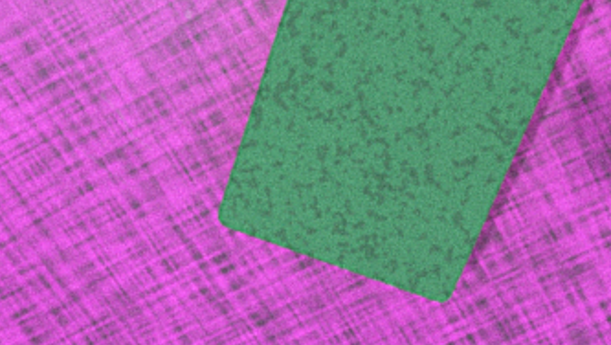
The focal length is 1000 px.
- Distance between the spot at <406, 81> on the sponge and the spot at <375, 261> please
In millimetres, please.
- around 52 mm
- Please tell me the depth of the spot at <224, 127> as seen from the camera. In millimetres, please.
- around 302 mm
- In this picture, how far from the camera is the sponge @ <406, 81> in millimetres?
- around 261 mm
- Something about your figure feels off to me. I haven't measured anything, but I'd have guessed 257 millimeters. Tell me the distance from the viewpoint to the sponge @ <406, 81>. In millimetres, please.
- around 261 mm
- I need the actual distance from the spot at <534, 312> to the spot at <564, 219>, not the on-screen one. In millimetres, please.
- around 33 mm
